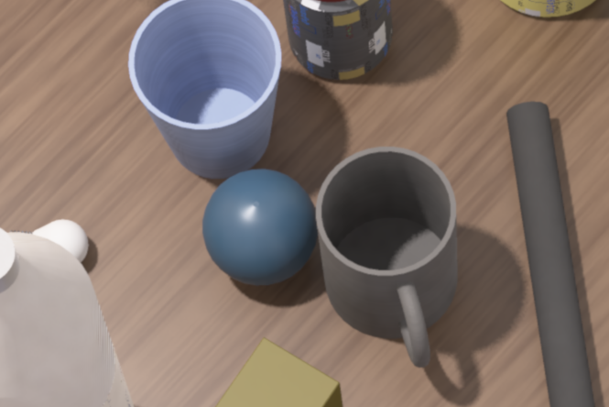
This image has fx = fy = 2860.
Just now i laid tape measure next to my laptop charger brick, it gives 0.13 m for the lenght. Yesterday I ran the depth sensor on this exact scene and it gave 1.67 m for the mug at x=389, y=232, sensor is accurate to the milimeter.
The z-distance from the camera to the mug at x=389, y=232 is 1.67 m.
